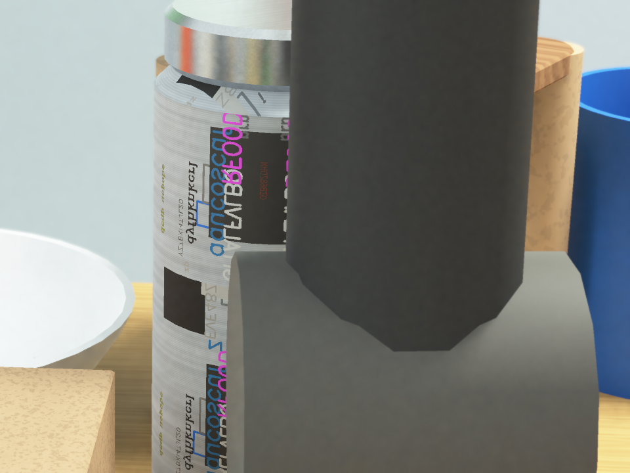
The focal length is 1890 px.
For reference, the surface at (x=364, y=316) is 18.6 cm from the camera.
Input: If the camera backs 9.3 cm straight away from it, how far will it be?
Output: 27.9 cm
